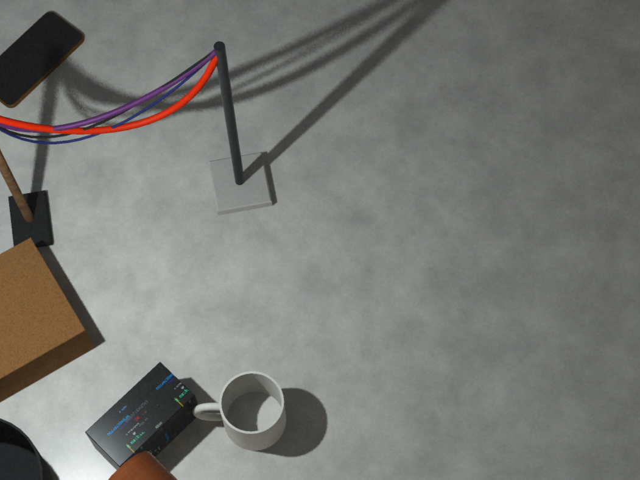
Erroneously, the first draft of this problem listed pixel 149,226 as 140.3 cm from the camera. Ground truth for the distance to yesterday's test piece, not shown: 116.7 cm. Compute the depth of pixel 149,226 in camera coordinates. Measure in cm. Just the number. 187.9
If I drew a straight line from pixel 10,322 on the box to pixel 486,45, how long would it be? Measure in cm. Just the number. 79.7
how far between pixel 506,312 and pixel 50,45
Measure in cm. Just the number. 77.4
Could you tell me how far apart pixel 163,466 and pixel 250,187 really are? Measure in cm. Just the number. 74.1
